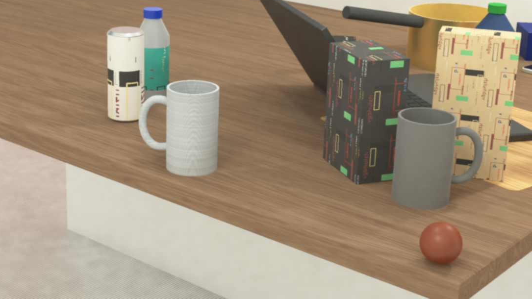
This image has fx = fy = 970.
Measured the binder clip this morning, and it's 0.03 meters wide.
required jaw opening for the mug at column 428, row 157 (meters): 0.11
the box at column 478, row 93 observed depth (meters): 1.2
